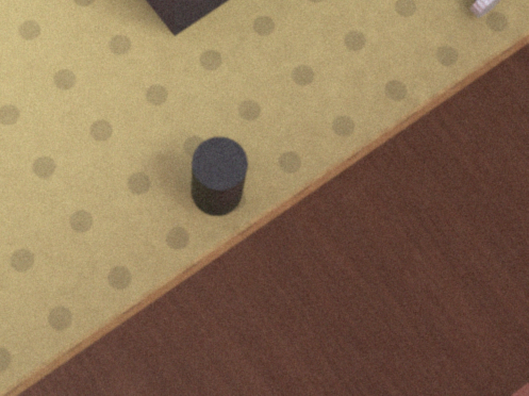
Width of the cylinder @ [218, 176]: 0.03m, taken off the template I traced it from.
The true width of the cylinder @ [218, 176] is 0.03m.
